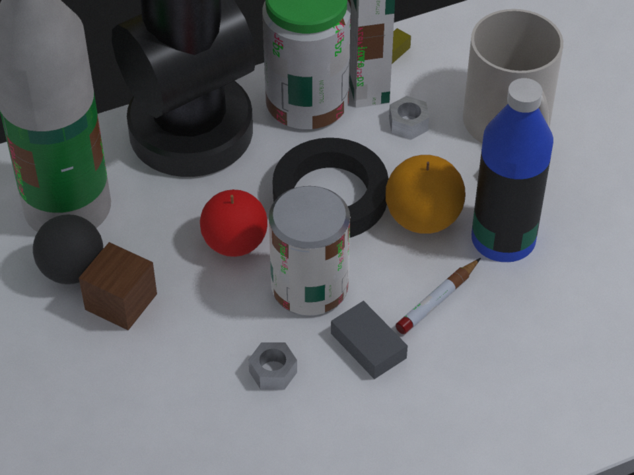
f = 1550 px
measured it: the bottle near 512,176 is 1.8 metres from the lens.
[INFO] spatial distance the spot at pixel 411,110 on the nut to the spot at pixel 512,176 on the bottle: 0.3 metres
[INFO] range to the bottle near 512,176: 1.8 metres
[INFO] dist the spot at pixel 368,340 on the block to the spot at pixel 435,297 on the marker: 0.1 metres
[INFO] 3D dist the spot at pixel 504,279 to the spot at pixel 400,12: 1.5 metres
